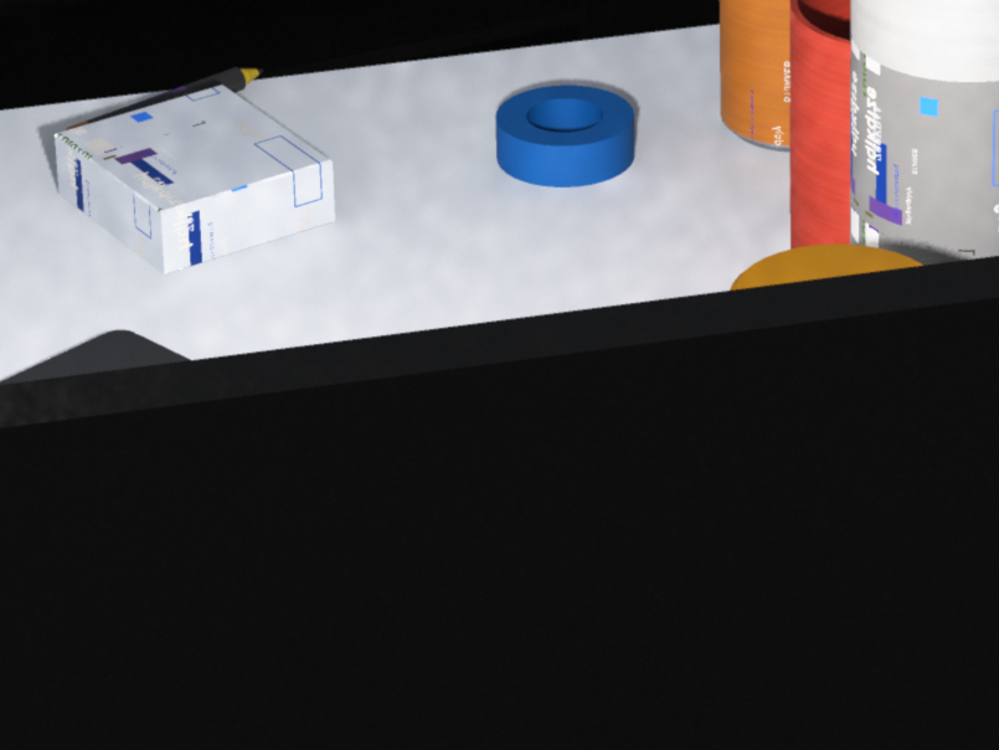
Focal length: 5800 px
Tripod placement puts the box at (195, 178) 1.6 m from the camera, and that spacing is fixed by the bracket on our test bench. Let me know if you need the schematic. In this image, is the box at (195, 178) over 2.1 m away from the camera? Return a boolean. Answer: False
